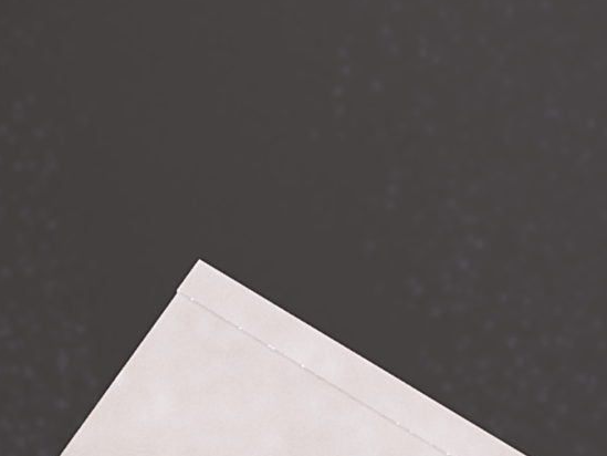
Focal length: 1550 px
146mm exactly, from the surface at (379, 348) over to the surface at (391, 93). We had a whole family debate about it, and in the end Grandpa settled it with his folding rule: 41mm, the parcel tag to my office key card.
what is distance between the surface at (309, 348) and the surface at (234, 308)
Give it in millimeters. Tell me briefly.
25 mm

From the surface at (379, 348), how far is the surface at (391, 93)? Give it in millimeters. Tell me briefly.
Straight line: 146 mm.

